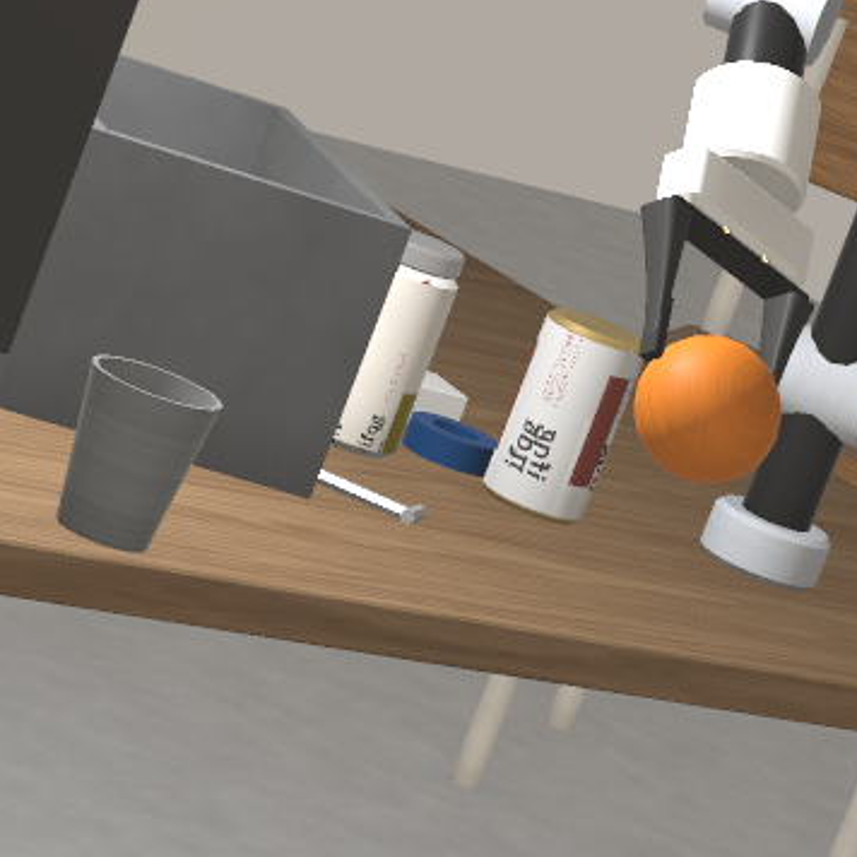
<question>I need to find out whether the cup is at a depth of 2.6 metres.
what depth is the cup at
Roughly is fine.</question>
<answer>2.5 metres or so.</answer>
